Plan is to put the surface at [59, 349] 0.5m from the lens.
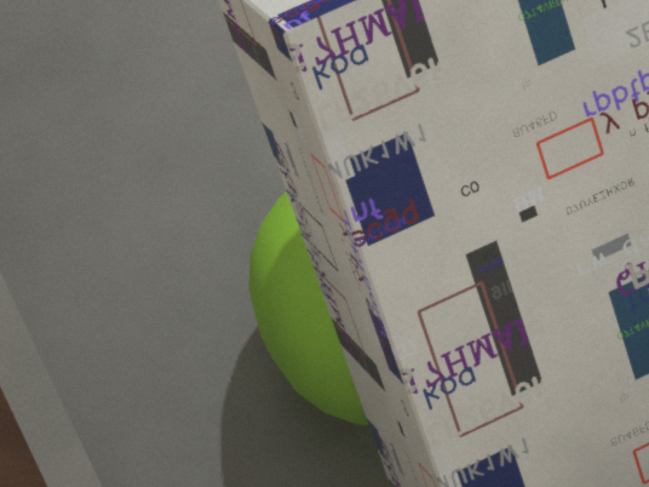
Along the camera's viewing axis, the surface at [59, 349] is 0.967m out.
